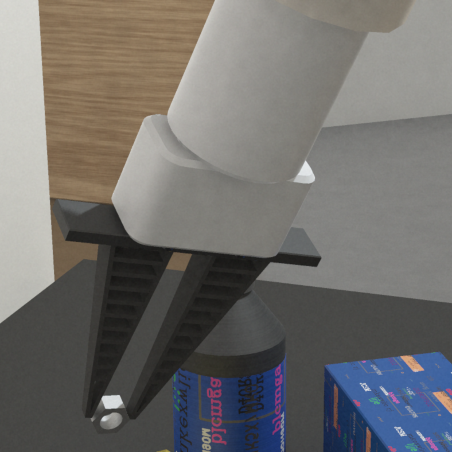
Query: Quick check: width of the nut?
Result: 0.6 in wide.
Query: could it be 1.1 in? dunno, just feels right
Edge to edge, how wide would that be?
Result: Probably around 0.6 in.
